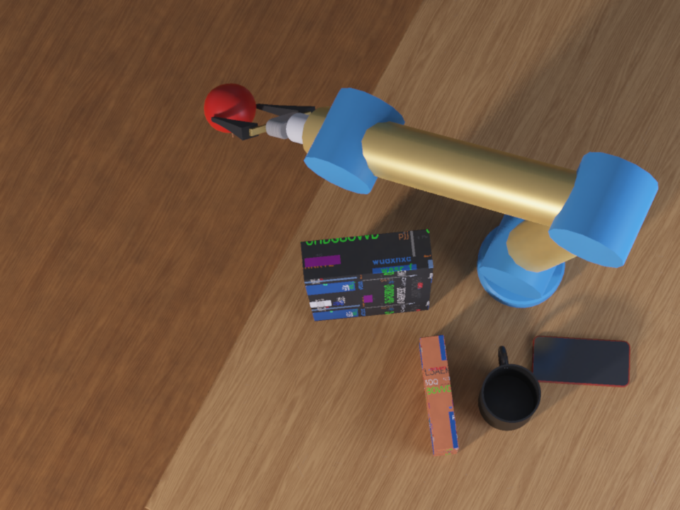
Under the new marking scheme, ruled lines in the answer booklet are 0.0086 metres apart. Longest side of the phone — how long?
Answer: 0.15 metres
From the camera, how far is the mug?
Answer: 2.38 metres
